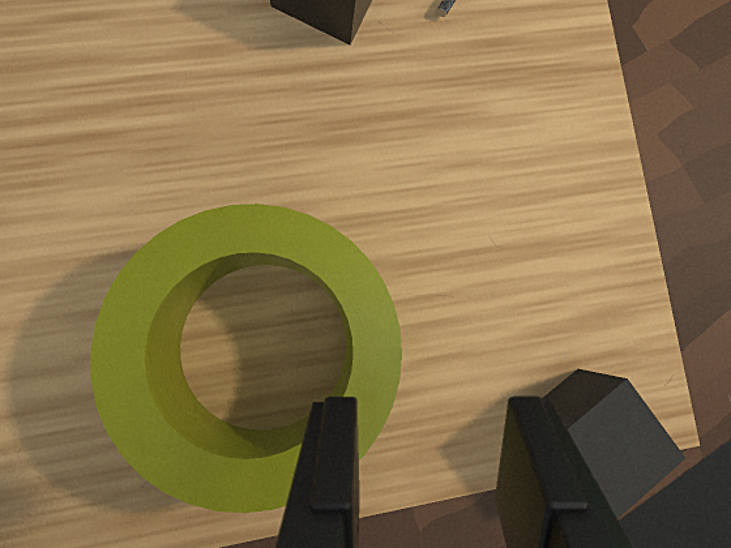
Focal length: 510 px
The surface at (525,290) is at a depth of 25.2 cm.
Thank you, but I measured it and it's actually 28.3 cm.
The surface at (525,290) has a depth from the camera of 28.3 cm.
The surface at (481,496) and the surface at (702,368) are 14.9 cm apart.
